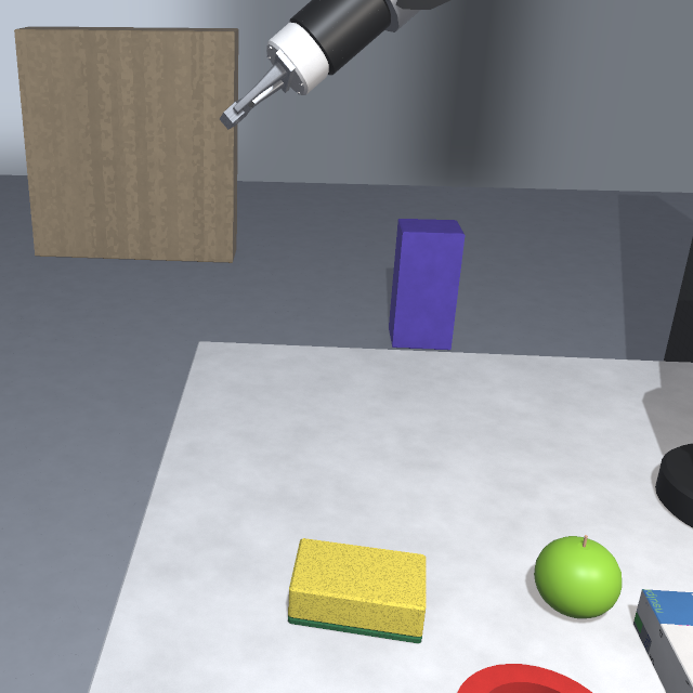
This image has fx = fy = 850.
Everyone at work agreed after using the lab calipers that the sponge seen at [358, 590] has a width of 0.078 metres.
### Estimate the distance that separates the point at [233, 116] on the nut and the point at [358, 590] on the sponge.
approx. 0.483 metres

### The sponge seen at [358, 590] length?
approx. 0.115 metres

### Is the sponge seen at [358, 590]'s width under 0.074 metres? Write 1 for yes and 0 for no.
0

